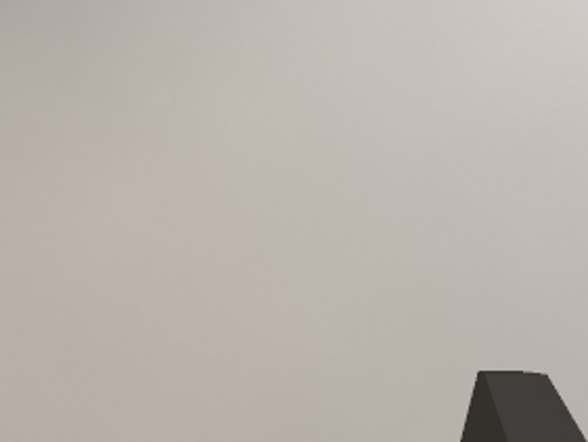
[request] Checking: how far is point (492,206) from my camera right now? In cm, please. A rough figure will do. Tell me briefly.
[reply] Roughly 18 cm.
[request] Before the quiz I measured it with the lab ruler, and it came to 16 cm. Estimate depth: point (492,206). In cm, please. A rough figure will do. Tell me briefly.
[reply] That's 16 cm.
